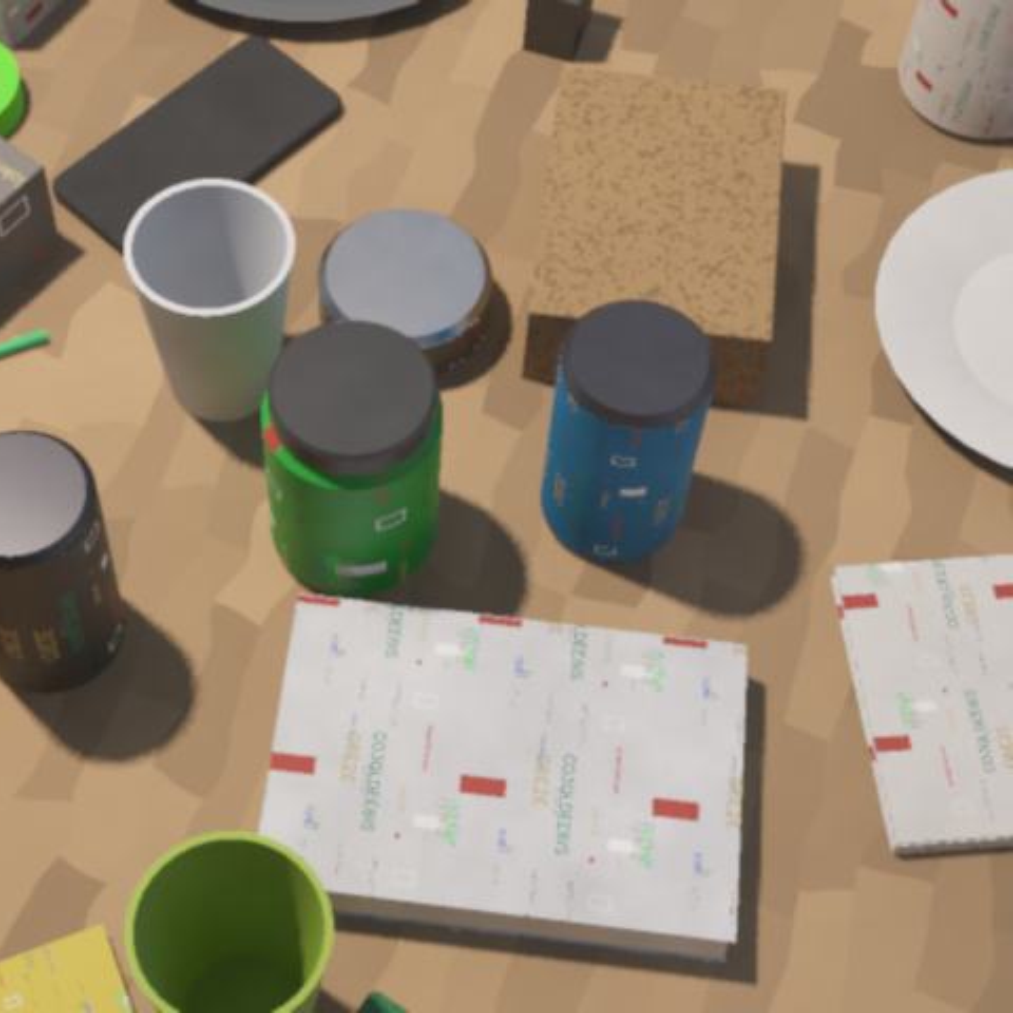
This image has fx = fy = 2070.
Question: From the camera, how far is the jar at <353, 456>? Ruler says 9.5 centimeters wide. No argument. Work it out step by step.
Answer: Actual size ≈ 9.5 cm, as given
Endpoints: (264, 459), (440, 459)
Apparent size = 440 - 264 = 176 px
Distance = focal length · actual size / apparent size = 2070 · 9.5 / 176 = 111.7 cm
